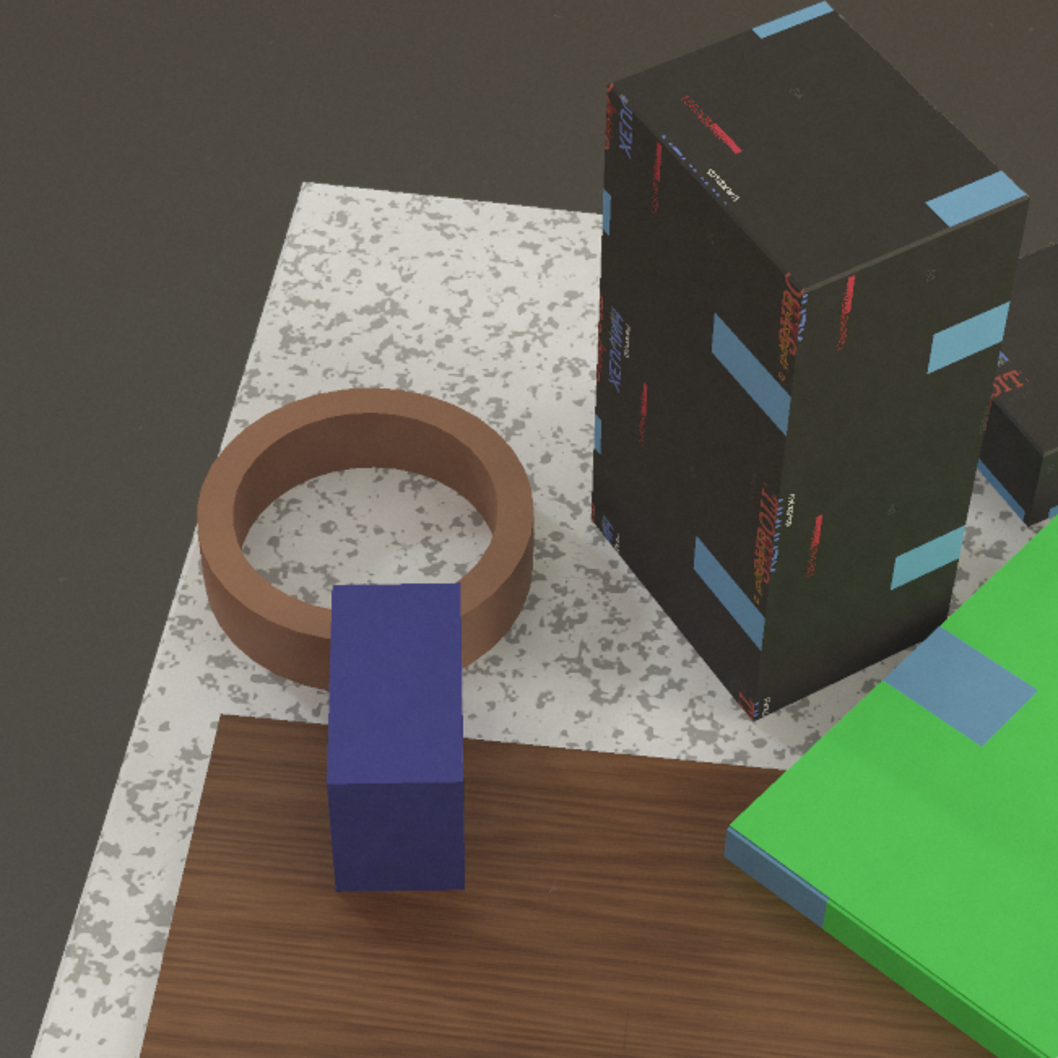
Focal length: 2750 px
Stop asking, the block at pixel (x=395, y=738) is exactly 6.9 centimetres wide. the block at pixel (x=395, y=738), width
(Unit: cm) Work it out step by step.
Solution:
Actual size ~ 6.9 cm, as given
So the width is 6.9 cm.
